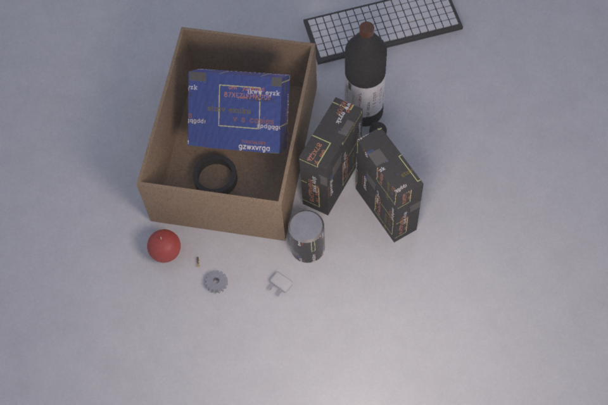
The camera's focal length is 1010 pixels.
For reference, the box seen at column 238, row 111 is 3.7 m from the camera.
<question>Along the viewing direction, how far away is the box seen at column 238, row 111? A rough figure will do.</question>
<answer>3.7 m from the camera.</answer>
